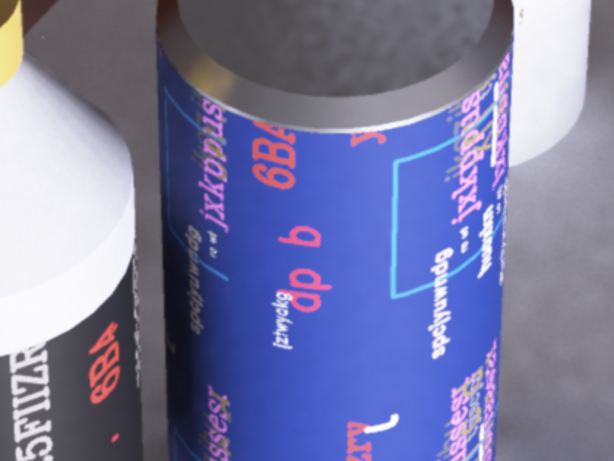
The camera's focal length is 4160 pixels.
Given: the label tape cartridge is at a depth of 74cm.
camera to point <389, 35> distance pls 75.3cm
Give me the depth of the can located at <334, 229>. 75.6cm
